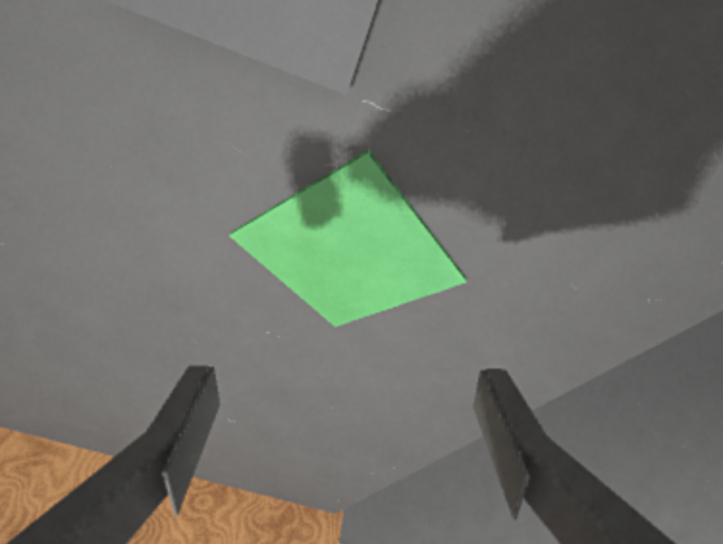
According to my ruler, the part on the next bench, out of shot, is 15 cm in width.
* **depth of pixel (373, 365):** 29 cm.
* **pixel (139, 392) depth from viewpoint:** 38 cm.
